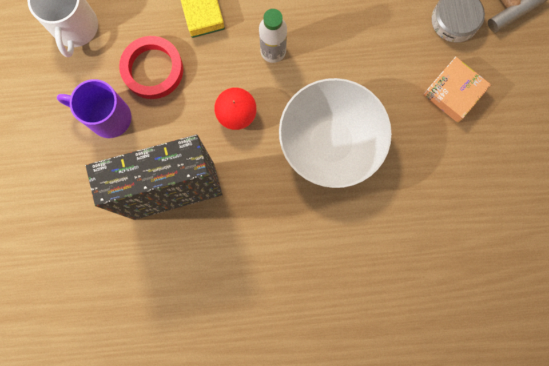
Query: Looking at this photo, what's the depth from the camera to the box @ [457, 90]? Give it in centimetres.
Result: 93.9 cm
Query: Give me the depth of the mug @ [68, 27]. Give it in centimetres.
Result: 91.3 cm
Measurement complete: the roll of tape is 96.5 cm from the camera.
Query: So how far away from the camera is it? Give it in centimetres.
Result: 96.5 cm
